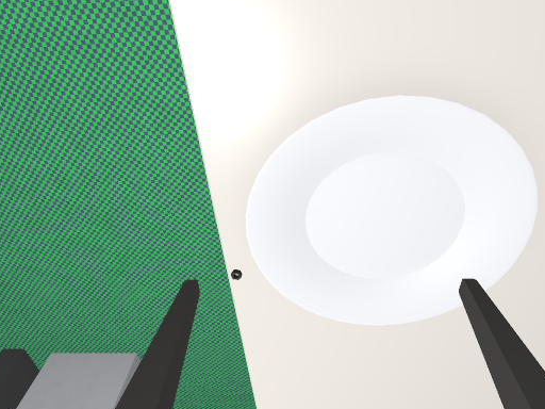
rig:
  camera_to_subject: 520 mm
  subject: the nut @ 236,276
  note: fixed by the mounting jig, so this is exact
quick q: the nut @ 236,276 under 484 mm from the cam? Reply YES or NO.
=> NO
